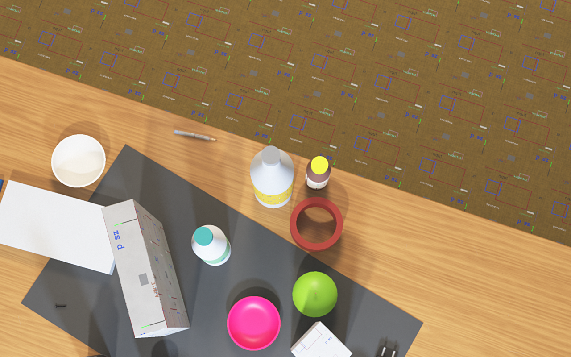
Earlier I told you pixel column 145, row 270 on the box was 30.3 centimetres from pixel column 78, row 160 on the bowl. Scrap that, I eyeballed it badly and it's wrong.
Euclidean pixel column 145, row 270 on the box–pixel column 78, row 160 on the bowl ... 42 centimetres
